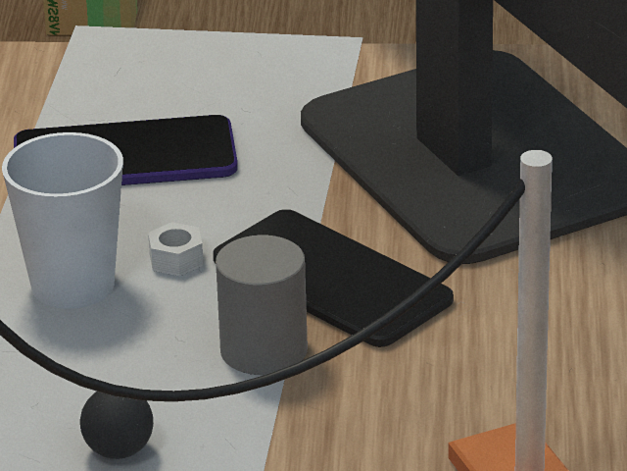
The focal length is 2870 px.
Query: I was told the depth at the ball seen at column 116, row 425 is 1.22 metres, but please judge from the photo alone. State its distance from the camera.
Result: 1.61 metres
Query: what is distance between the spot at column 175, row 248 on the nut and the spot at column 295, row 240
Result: 0.08 metres
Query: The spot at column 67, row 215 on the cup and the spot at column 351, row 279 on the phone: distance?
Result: 0.18 metres
